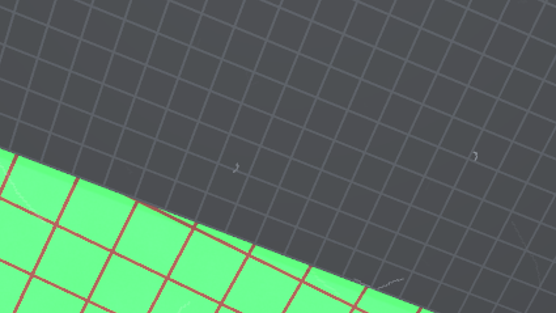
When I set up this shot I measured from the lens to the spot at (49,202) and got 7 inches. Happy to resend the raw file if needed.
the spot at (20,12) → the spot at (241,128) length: 2 inches.
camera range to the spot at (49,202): 7 inches.
